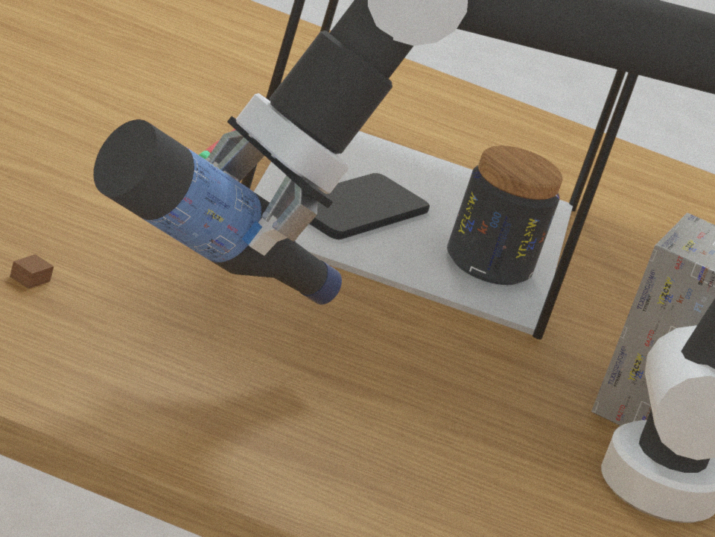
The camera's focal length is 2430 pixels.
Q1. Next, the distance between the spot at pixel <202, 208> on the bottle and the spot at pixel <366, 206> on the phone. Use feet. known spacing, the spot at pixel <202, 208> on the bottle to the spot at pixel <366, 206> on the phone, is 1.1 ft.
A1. 1.1 ft

